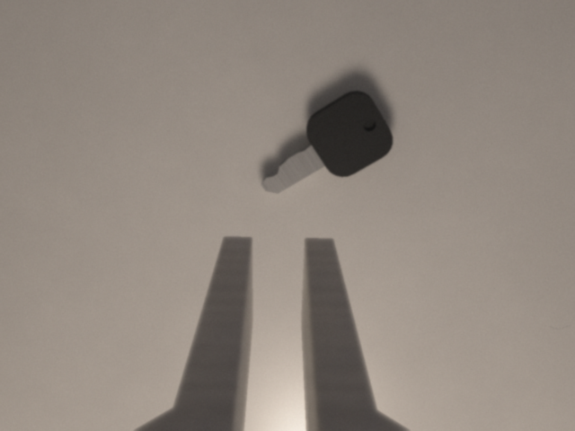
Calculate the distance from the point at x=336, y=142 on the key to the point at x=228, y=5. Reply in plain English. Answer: Going straight from the point at x=336, y=142 on the key to the point at x=228, y=5 covers 5.2cm.
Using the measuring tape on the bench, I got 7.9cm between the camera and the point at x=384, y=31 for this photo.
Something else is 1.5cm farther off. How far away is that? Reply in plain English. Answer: That comes to 9.4cm.
